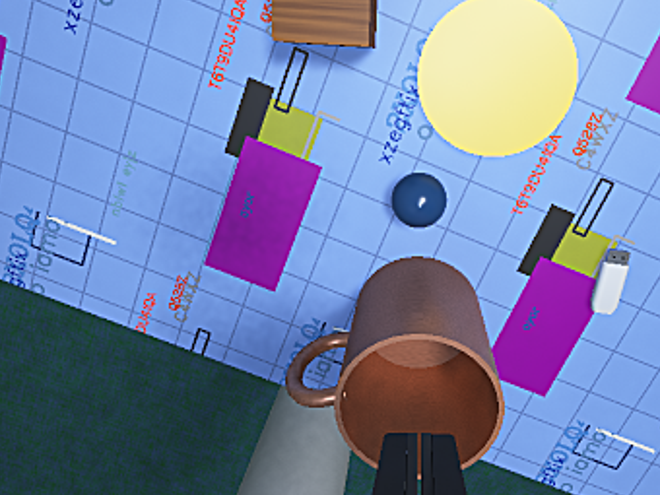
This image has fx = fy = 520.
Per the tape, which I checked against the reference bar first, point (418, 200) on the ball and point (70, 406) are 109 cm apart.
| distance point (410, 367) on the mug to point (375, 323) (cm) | 8 |
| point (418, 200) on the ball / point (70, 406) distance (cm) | 109 |
